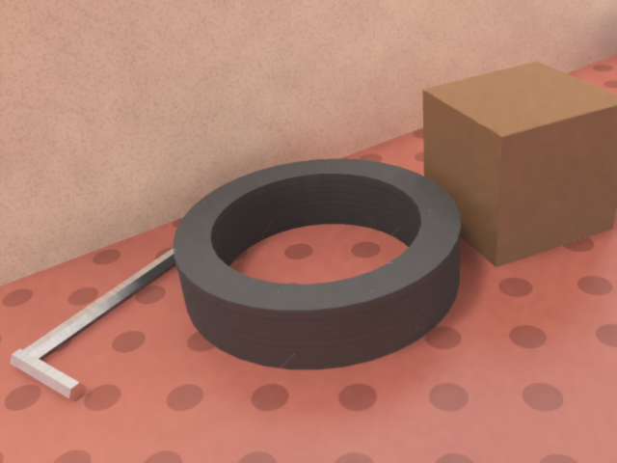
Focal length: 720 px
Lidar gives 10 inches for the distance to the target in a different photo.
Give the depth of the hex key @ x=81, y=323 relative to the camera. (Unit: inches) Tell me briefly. Close to 10 inches.
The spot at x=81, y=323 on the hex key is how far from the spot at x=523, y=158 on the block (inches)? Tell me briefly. About 6 inches, straight-line.
